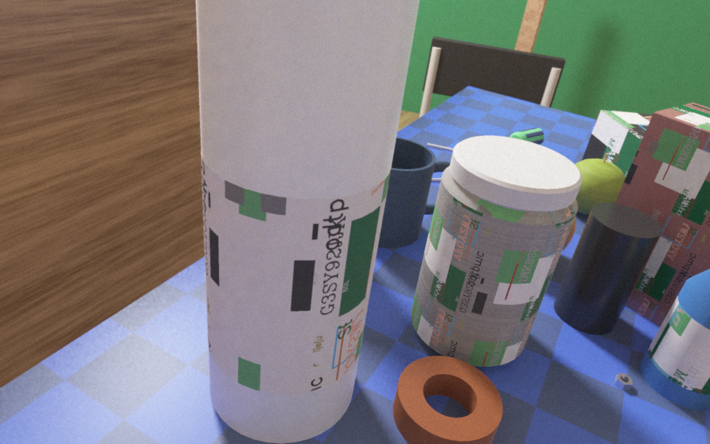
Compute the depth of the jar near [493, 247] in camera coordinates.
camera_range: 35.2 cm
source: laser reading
35.2 cm.
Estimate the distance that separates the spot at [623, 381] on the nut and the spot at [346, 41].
35.2 cm.
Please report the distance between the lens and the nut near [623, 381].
41.2 cm.
